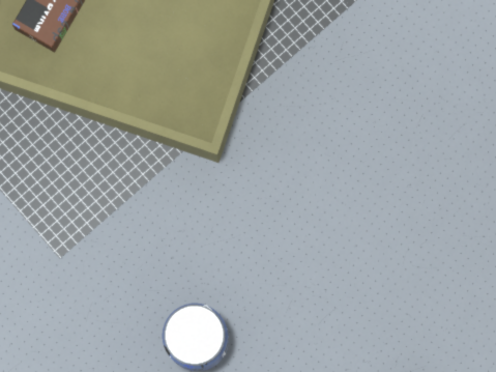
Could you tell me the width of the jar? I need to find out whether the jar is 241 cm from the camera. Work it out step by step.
Depth ≈ 255.9 cm
Edges: (163, 337), (228, 337)
Size in pixels = 228 − 163 = 65 px
Focal length ≈ 2700 px
Actual size = depth × size in pixels / focal length = 255.9 × 65 / 2700 = 6.2 cm
